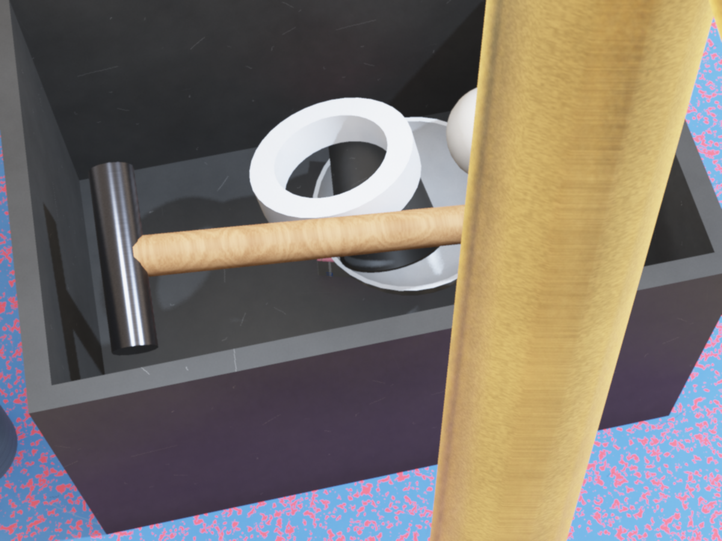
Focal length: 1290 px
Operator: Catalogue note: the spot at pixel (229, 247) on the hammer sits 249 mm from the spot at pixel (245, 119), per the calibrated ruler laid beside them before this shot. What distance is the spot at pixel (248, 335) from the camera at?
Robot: 944 mm.
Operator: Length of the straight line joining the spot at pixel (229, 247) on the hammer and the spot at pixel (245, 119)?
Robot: 249 mm.
